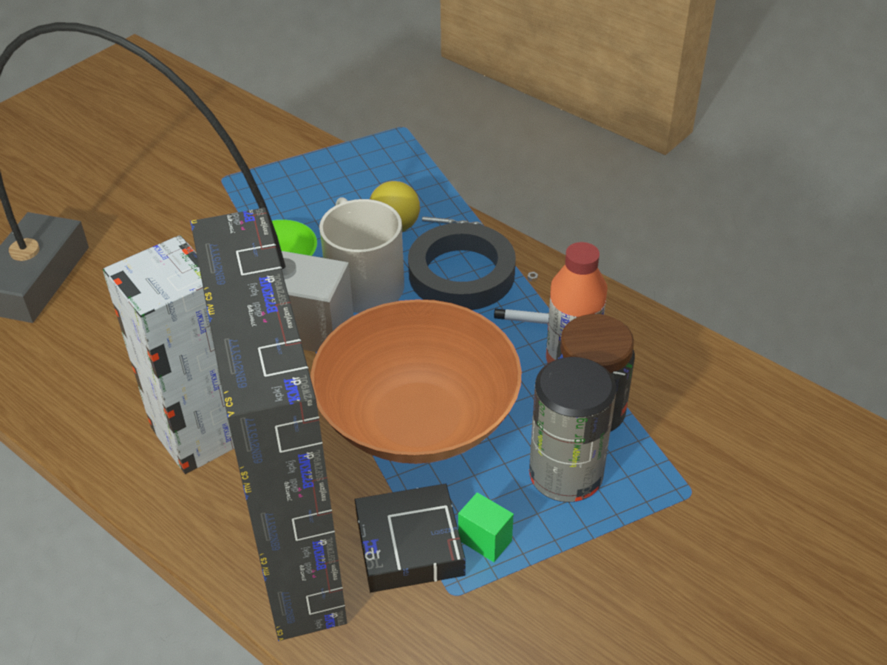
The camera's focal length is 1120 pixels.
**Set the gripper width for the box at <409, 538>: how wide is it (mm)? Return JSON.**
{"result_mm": 80}

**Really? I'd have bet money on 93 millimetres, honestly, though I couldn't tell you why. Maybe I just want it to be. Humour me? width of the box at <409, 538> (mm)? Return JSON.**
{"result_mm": 80}

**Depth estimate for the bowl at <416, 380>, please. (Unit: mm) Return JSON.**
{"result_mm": 1075}

